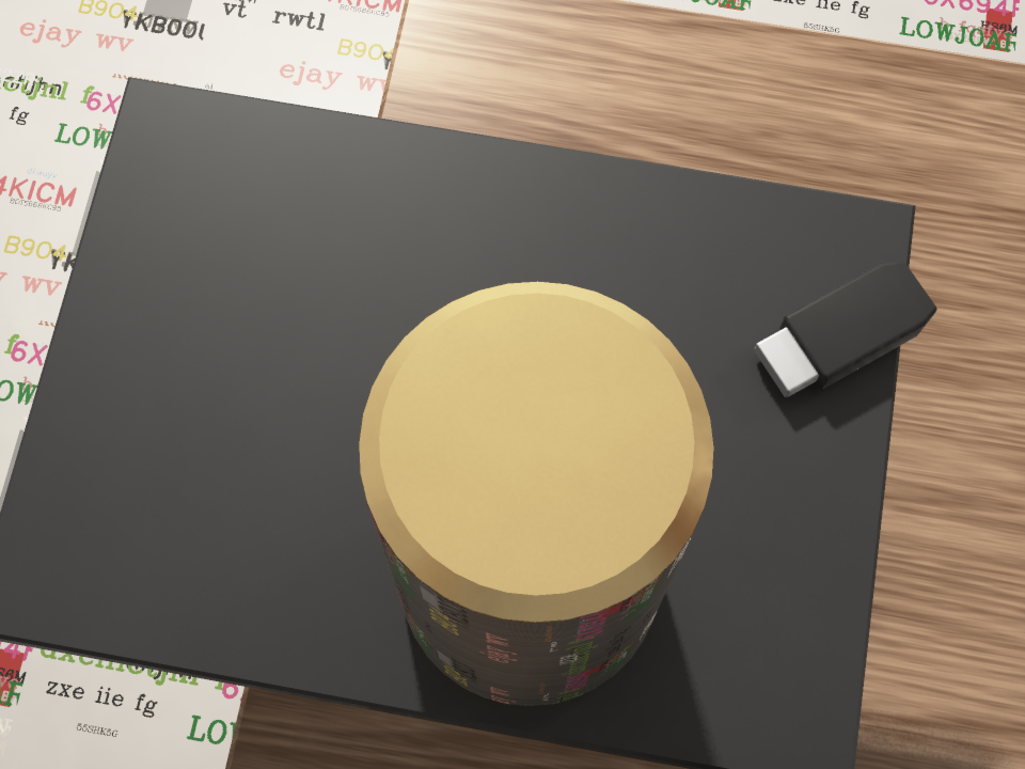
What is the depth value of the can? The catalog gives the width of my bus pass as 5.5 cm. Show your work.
Physical span: about 6.4 cm
Endpoints: (364, 413), (680, 559)
Span in the image = sqrt((680 - 364)^2 + (559 - 413)^2) = 348 px
Focal length: about 1580 px
Distance = focal length * physical span / span in the image = 1580 * 6.4 / 348 = 29.1 cm
